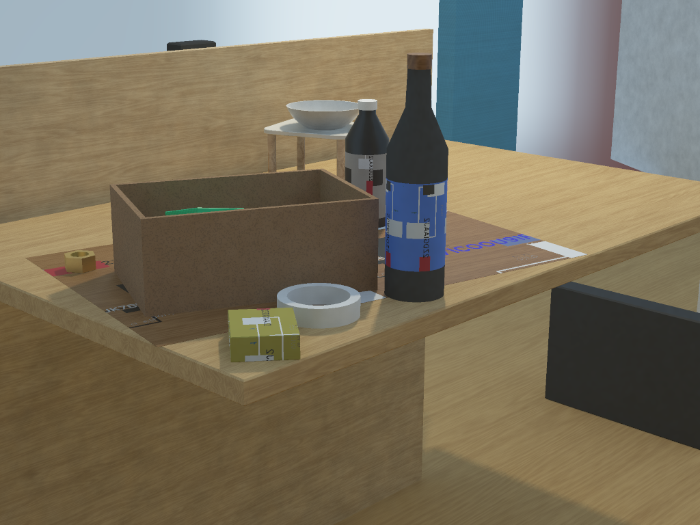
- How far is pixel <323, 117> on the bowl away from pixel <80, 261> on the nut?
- 0.61 m.
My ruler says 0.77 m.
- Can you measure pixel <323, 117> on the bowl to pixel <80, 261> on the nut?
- 0.77 m.
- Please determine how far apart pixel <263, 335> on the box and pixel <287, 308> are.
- 0.12 m.
